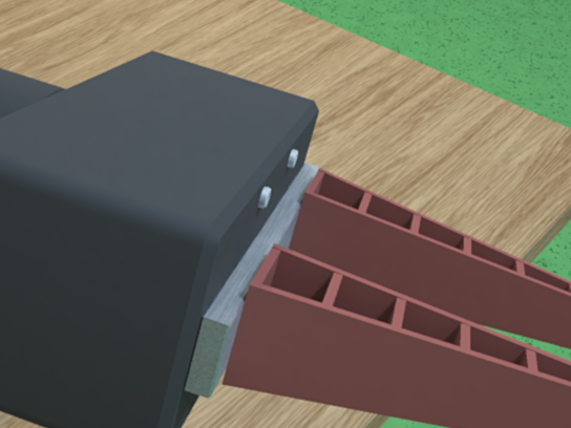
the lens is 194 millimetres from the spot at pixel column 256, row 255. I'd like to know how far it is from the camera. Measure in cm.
19.4 cm.
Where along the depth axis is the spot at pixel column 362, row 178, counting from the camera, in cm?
81.2 cm.
